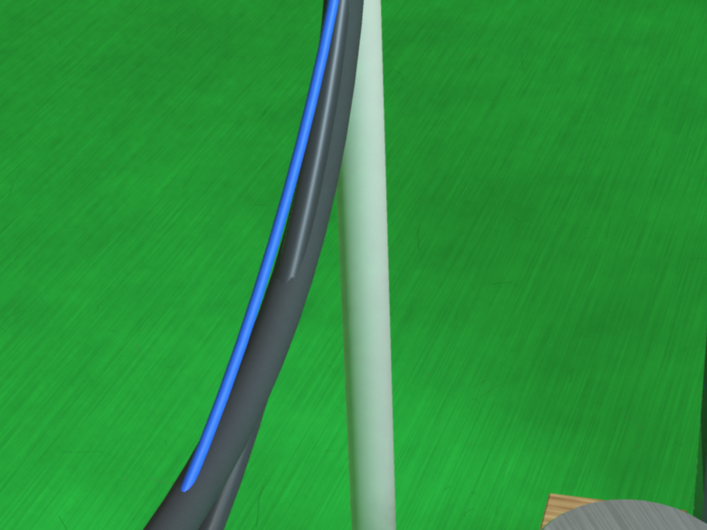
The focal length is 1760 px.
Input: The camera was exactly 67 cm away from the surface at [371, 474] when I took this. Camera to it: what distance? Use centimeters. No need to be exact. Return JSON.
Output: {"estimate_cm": 67}
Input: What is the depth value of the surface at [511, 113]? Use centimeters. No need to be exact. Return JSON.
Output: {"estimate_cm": 116}
